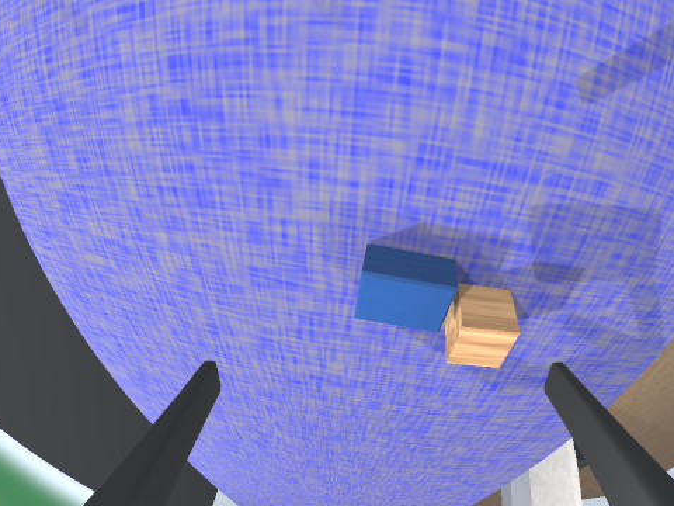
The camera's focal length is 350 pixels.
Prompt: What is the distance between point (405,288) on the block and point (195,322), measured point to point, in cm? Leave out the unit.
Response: 15.8

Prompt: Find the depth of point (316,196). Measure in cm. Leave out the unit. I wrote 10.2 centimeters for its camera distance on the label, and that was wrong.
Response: 15.2

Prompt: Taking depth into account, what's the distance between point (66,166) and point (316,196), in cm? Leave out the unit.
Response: 16.1

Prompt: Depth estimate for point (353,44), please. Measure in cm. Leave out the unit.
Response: 10.9

